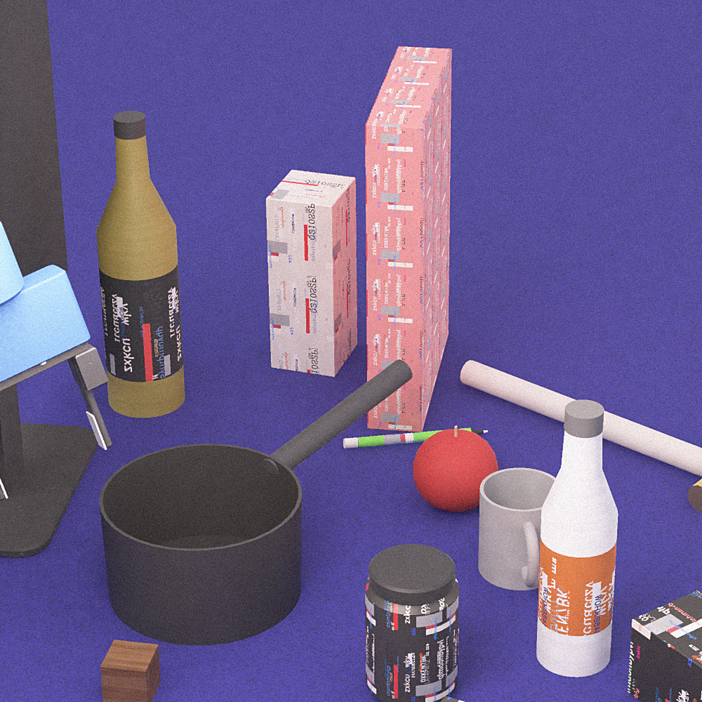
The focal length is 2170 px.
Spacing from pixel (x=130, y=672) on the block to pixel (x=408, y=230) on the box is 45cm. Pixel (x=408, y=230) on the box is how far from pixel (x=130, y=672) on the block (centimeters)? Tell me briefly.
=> It comes to 45cm.
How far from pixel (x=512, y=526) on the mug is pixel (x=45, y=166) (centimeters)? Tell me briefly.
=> 54cm
